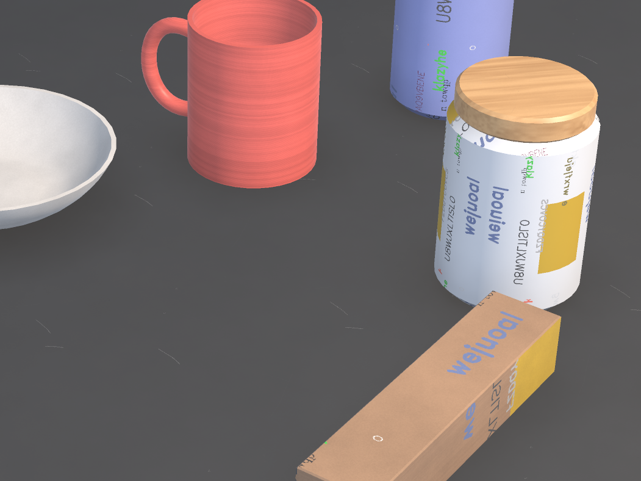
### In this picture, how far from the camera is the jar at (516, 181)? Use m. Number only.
1.01

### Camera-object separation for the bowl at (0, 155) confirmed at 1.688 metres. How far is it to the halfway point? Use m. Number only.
0.844

